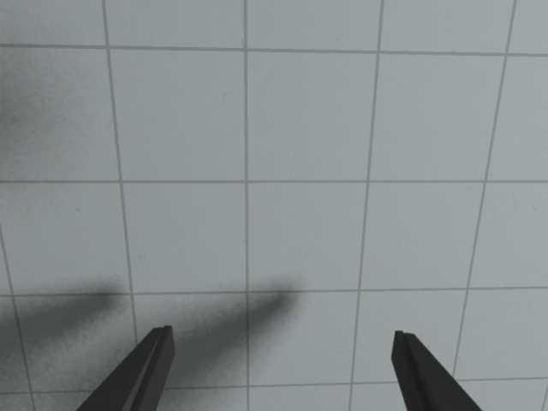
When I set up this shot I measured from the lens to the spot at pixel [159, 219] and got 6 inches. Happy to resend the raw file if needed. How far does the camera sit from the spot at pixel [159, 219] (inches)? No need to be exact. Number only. 6
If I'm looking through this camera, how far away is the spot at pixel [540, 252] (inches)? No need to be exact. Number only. 7
